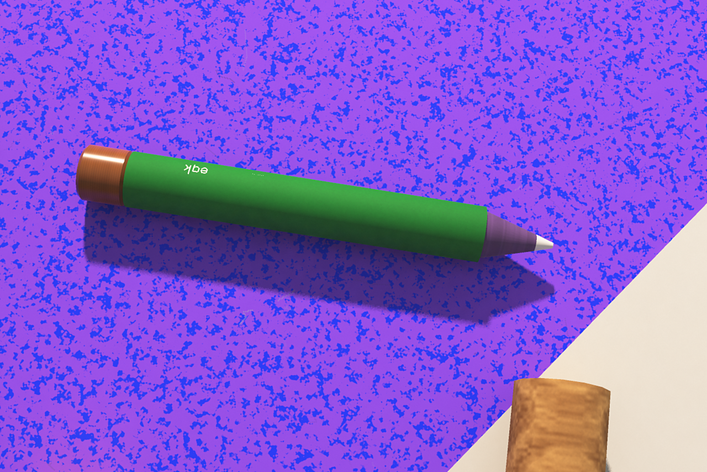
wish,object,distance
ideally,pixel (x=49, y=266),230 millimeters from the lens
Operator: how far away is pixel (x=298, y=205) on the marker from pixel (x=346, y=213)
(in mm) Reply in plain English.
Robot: Between pixel (x=298, y=205) on the marker and pixel (x=346, y=213), the distance is 13 millimeters.
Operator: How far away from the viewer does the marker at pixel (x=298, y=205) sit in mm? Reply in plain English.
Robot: The distance from the camera to the marker at pixel (x=298, y=205) is 266 millimeters.
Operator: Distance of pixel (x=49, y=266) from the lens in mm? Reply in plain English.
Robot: In camera coordinates, pixel (x=49, y=266) has a depth of 274 millimeters.
